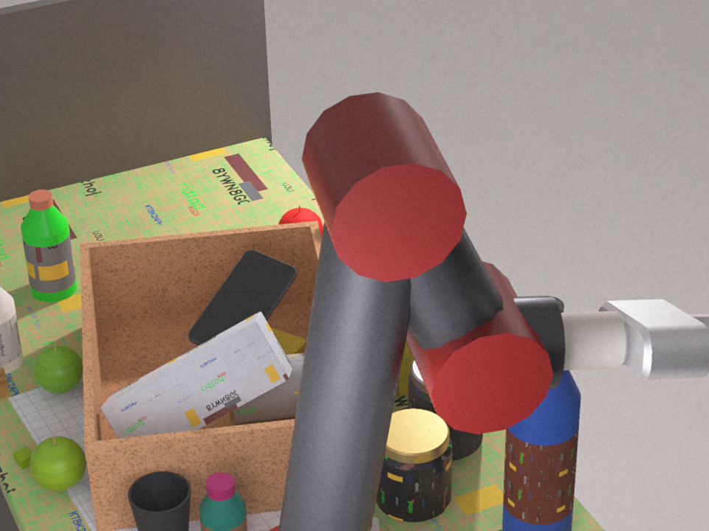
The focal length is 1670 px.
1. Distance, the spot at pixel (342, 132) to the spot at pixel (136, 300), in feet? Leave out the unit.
3
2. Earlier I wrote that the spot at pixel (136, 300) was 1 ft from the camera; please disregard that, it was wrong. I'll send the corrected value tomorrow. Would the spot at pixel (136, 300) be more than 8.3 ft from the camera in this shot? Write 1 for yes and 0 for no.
0
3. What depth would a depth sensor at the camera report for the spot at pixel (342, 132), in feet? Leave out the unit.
4.3
